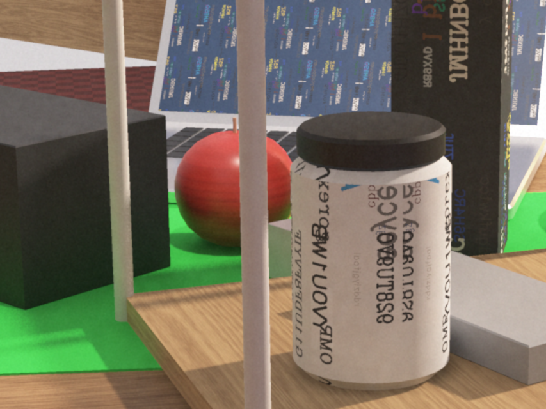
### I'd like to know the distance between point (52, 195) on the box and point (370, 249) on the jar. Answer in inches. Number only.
10.4

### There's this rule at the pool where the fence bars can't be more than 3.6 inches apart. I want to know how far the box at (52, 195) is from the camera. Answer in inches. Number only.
37.1

